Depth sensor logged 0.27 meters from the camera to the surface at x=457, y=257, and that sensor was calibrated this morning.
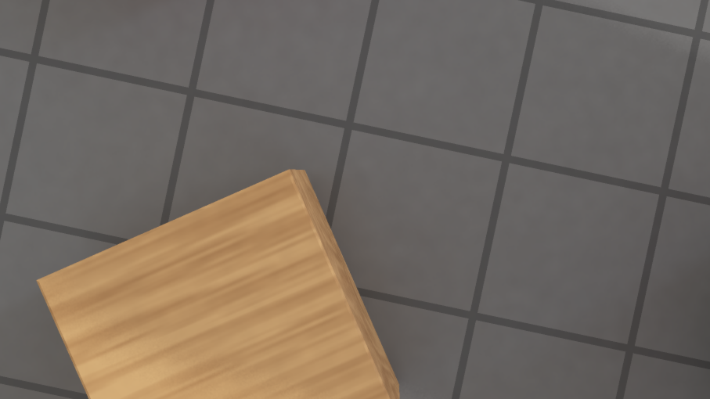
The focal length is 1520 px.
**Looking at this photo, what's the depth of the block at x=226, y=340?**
That's 0.229 meters.

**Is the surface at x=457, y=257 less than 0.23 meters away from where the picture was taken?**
no

